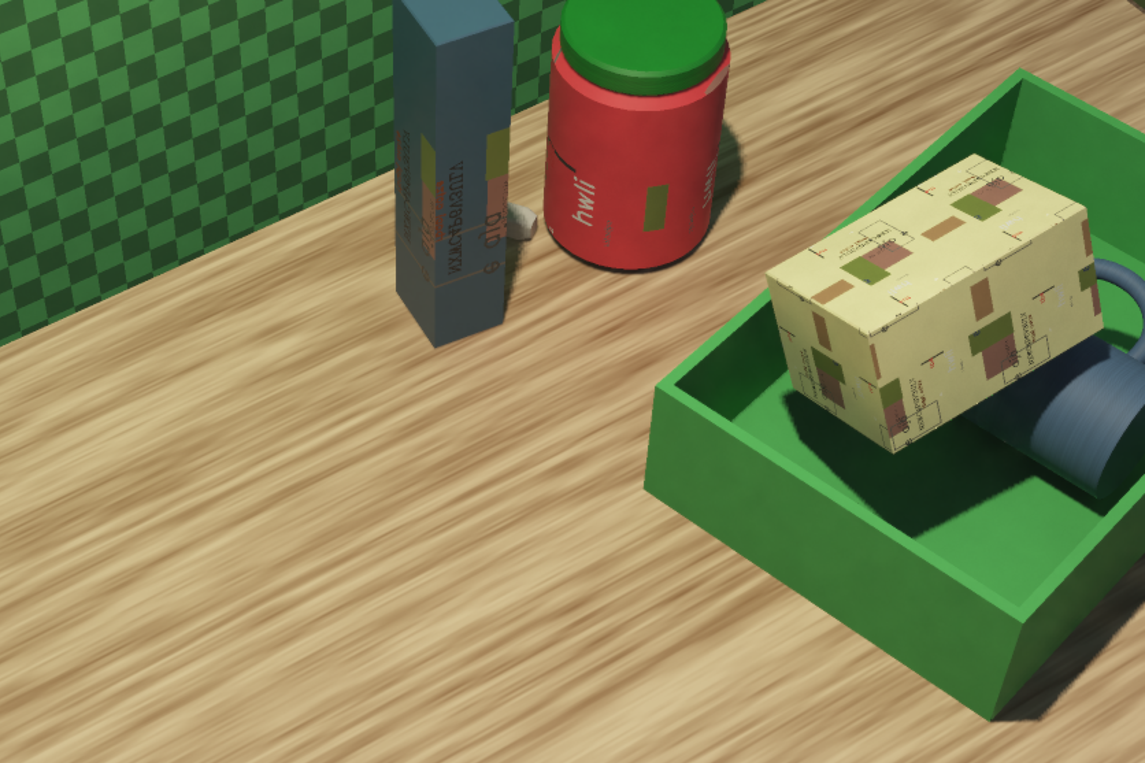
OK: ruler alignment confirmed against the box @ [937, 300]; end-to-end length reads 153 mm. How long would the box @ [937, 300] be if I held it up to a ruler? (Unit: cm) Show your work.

Physical size = 15.3 cm (given)
No estimate is needed, so the answer is 15.3 cm.
